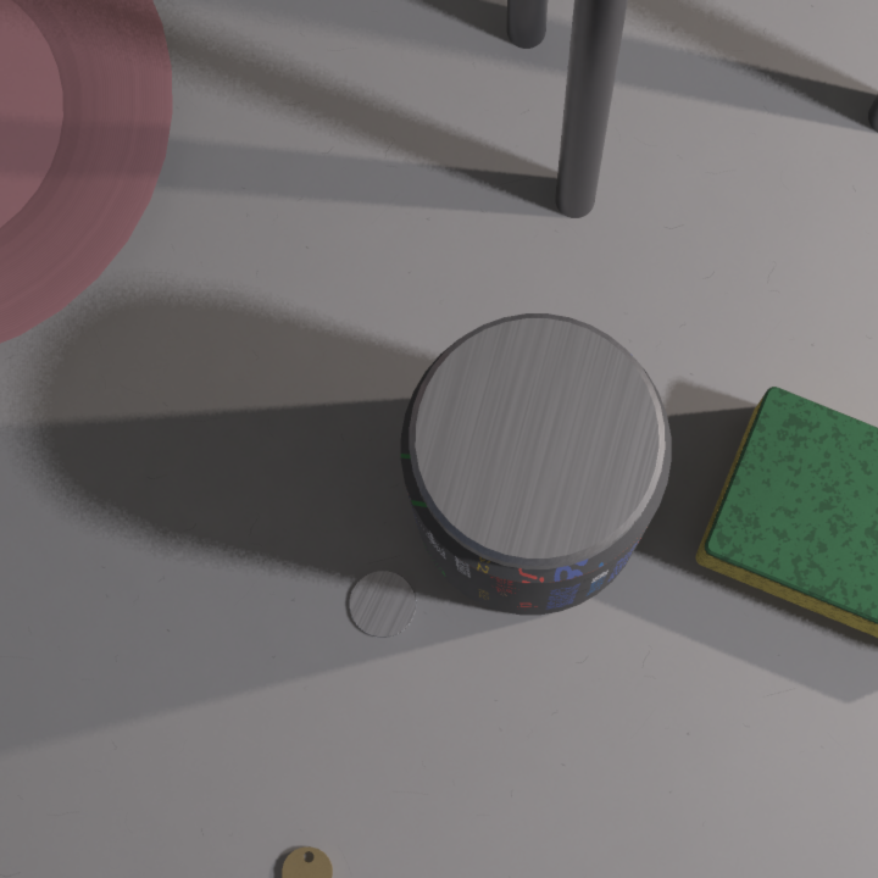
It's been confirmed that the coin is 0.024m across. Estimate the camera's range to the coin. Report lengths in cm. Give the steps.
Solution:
Physical size: about 2.4 cm (as stated)
Endpoints: (349, 604), (415, 604)
Apparent size = 415 - 349 = 66 px
Focal length: about 2120 px
Distance from the camera = focal length * physical size / apparent size = 2120 * 2.4 / 66 = 77.1 cm
